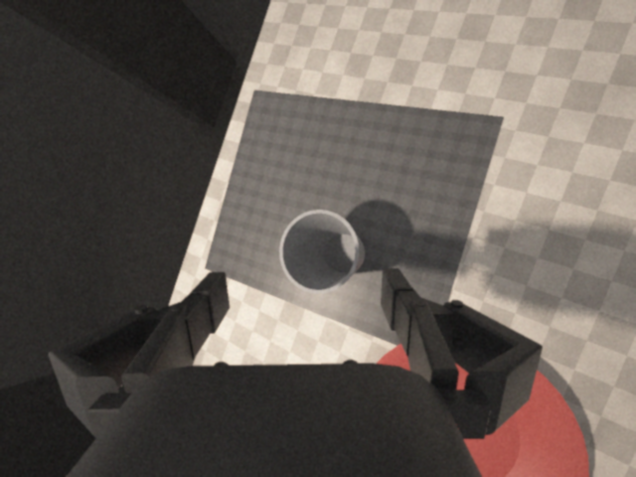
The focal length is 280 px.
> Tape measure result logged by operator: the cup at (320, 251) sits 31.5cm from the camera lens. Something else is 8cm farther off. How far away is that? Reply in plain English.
That would be 39.5cm.
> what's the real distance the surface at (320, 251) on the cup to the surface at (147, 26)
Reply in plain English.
I get 137.1cm.
